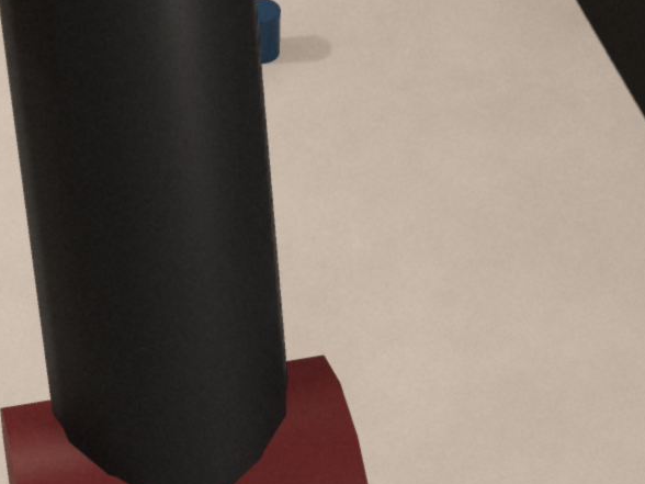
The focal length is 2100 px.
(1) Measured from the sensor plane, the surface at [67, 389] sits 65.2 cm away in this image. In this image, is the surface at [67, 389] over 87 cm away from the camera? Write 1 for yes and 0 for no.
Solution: 0
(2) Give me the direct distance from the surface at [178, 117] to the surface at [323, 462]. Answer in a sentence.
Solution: It comes to 12.7 cm.
